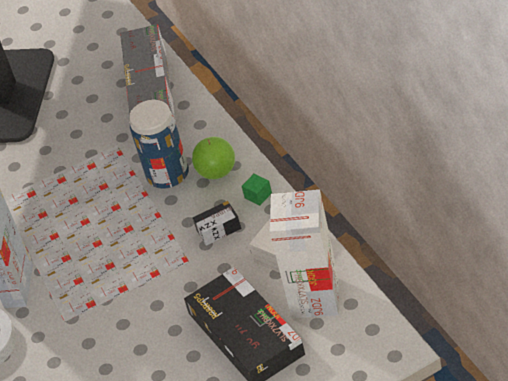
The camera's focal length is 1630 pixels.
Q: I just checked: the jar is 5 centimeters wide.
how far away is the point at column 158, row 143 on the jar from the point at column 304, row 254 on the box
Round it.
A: about 27 centimeters
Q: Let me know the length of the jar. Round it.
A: about 11 centimeters
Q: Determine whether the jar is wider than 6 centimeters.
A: no
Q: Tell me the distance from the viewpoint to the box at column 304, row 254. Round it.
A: about 164 centimeters
